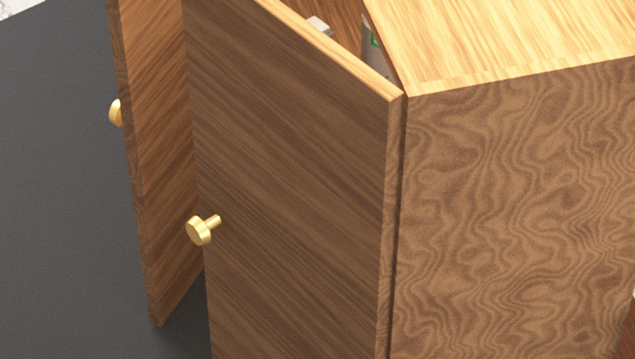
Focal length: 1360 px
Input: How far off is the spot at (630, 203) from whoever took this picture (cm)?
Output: 107.5
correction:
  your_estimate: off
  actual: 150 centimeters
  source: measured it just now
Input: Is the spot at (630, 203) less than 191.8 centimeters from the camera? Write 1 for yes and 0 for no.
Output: 1
